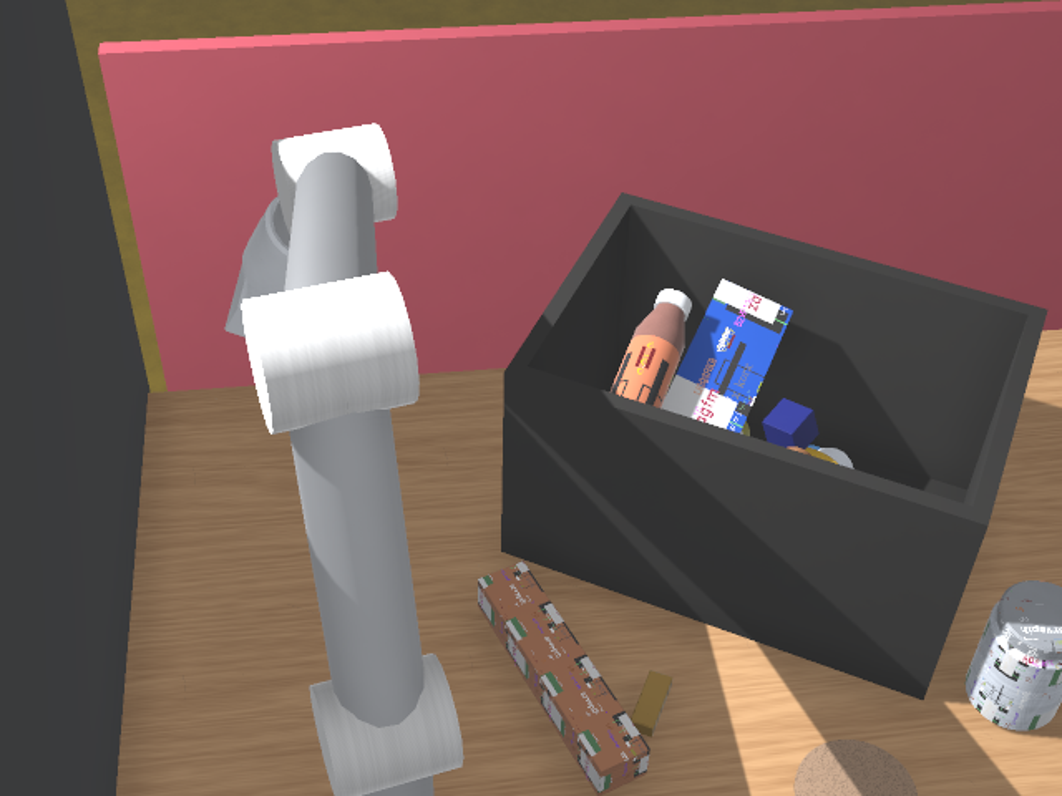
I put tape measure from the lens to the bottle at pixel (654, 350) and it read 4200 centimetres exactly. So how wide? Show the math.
4200 centimetres can't be right, so I'll go by the picture.
Depth ~ 121.4 cm
Endpoints: (632, 336), (680, 355)
Span in pixels = sqrt((680 - 632)**2 + (355 - 336)**2) = 52 px
Focal length ~ 1480 px
Real span = depth * span in pixels / focal length = 121.4 * 52 / 1480 = 4.3 cm
